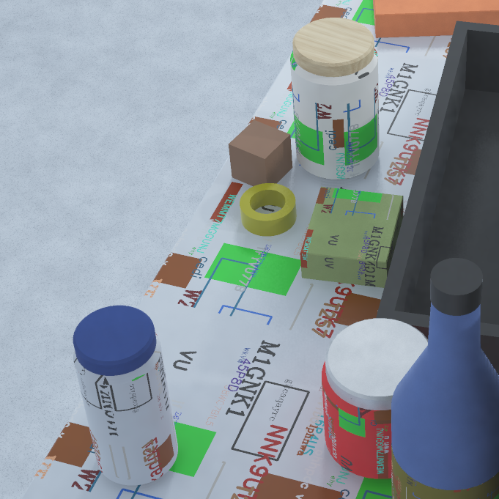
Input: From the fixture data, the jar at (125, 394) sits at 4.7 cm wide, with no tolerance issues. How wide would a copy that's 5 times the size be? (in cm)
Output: 23.5 centimeters
